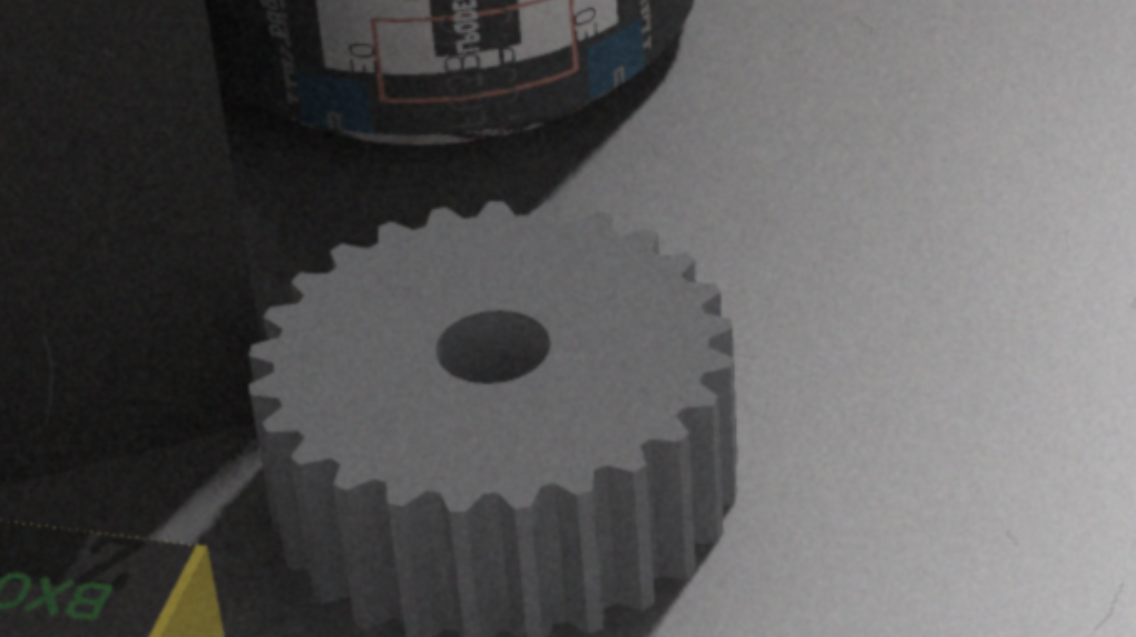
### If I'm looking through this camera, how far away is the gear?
approx. 353 mm

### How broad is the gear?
approx. 59 mm

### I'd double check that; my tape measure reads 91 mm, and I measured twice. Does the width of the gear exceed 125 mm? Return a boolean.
false

